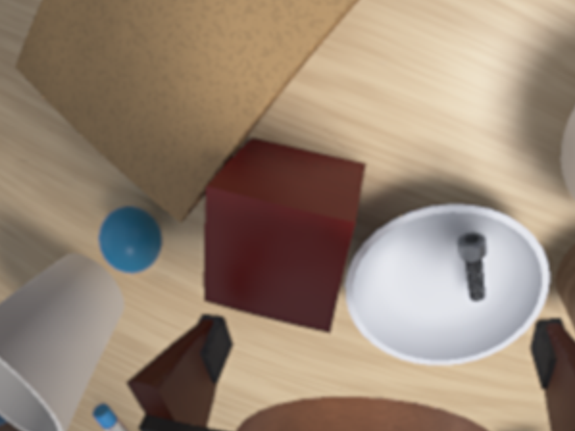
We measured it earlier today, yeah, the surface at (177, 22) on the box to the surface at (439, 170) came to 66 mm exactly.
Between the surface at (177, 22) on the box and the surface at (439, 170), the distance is 66 mm.
